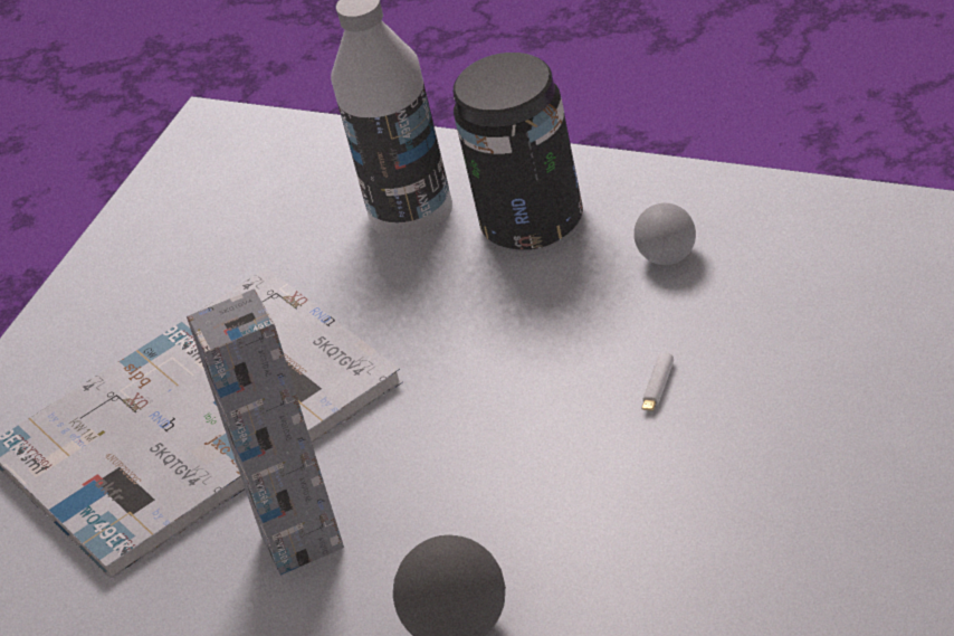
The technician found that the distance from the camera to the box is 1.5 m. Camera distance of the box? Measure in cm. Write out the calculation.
Distance from the camera = 150.0 cm (from the question)
Answer: 150.0 cm
